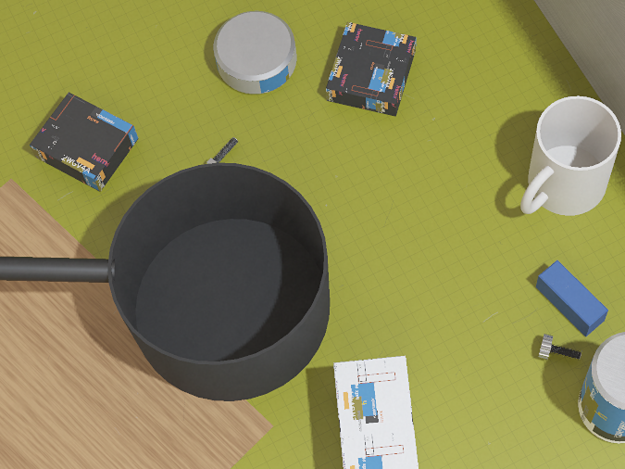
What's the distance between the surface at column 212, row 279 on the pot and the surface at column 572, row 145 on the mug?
about 0.39 metres
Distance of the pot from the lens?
about 1.39 metres
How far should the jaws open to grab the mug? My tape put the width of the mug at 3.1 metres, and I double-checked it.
About 0.08 metres, going by the photo. Is 3.1 metres a typo?
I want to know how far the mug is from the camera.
about 1.44 metres
